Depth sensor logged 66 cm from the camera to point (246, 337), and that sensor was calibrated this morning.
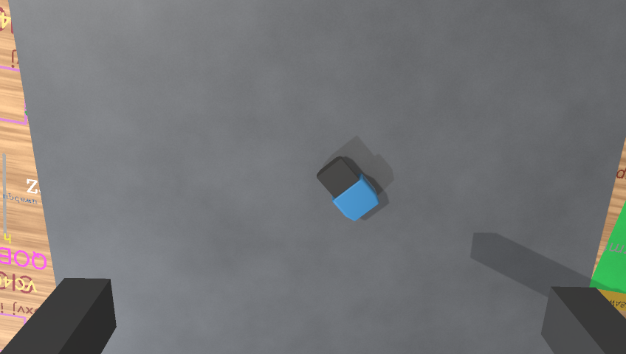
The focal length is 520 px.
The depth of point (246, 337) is 66 cm.
